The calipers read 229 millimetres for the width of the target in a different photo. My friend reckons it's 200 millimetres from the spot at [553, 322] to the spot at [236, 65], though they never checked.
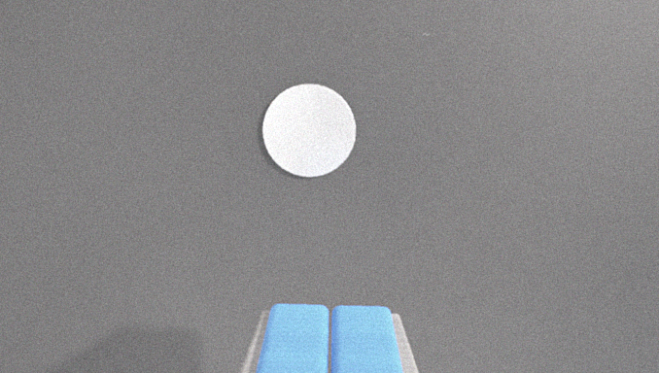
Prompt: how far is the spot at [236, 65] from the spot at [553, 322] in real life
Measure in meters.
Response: Roughly 0.107 m.

